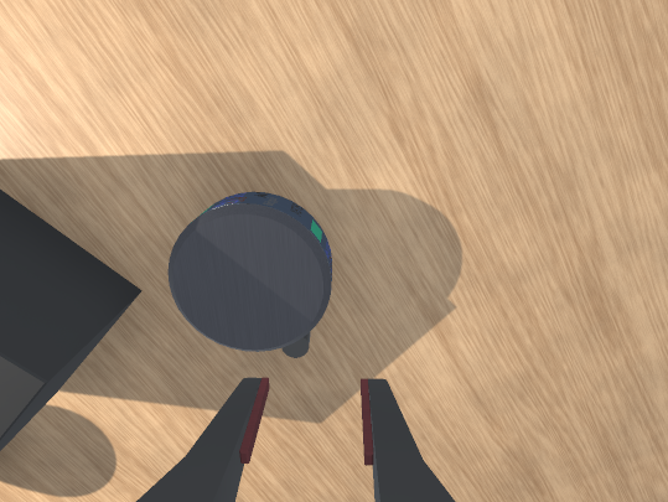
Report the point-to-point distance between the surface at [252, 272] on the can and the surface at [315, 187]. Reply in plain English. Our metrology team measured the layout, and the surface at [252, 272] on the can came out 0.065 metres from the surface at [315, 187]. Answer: Straight line: 0.065 metres.
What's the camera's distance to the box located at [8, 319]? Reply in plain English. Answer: 0.186 metres from the camera.
